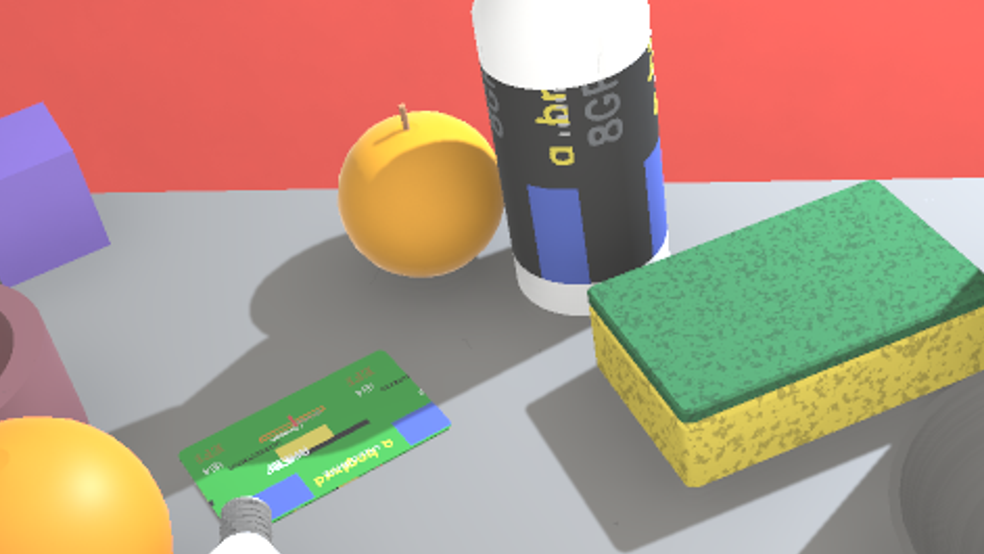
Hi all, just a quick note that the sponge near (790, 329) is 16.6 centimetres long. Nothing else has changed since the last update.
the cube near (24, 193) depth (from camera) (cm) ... 84.8
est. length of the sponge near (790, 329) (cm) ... 16.6
